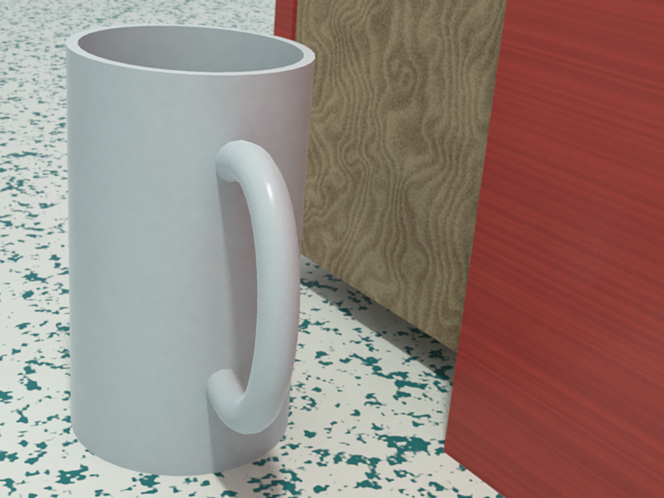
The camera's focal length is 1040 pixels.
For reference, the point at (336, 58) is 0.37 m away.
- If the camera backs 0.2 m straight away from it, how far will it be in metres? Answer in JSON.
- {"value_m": 0.57}
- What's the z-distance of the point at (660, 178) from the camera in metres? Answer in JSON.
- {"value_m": 0.234}
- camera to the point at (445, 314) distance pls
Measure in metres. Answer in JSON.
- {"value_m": 0.342}
